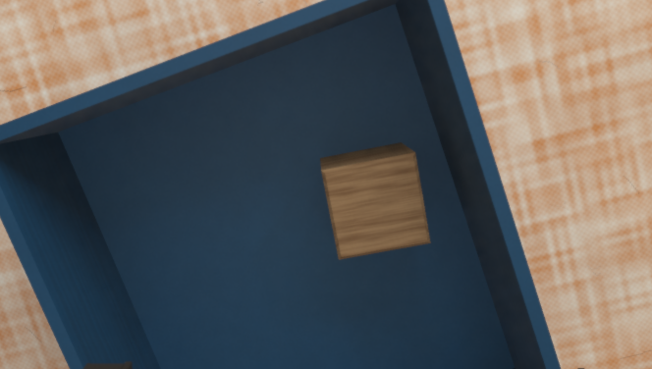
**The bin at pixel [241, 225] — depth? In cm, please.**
22

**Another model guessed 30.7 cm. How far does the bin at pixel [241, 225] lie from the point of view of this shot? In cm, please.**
22

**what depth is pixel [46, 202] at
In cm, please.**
18.7

